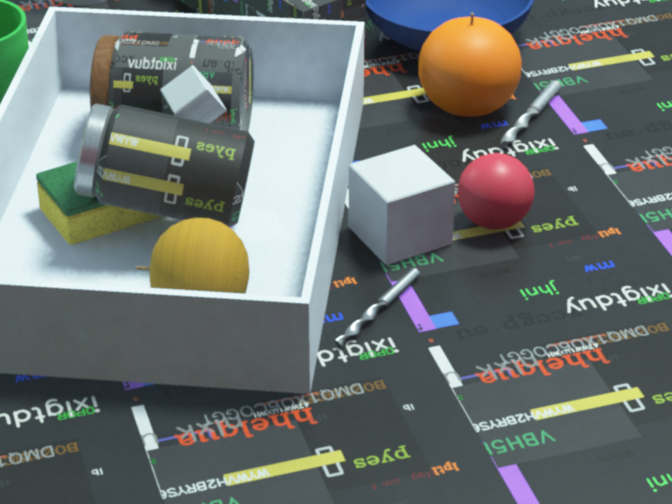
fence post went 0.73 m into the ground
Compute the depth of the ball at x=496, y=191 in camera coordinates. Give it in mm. About 1321 mm.
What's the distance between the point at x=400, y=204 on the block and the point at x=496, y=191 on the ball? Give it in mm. About 75 mm.
